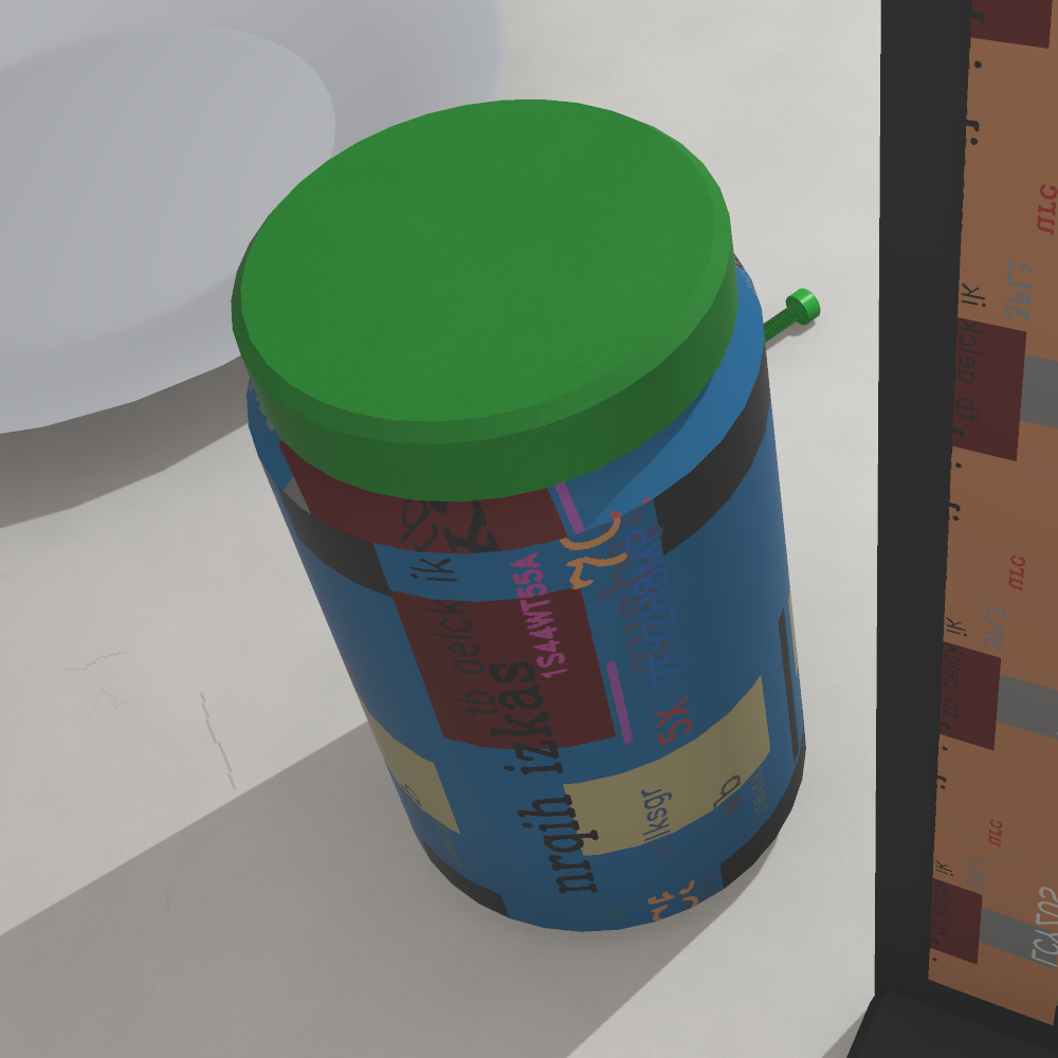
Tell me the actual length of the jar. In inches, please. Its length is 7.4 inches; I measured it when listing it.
7.4 inches
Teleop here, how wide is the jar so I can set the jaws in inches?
3.8 inches
